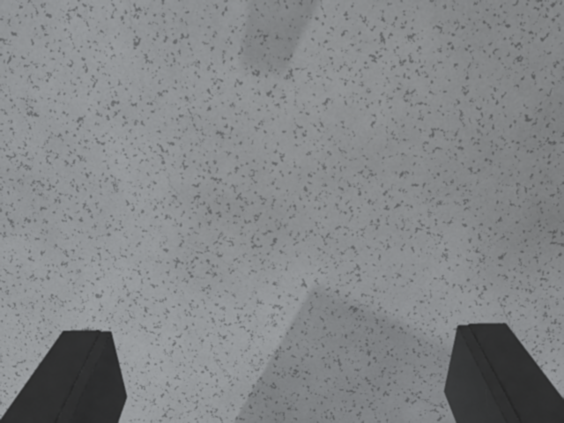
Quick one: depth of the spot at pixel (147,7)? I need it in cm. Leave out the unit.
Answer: 11.5
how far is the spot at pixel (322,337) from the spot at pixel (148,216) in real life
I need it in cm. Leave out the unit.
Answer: 6.1
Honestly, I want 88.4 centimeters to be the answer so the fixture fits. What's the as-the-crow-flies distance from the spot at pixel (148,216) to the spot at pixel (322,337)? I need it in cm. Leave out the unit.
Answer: 6.1
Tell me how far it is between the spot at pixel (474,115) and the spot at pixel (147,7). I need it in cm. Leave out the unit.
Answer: 8.6
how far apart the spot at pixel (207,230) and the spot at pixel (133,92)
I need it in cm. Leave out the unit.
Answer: 4.1
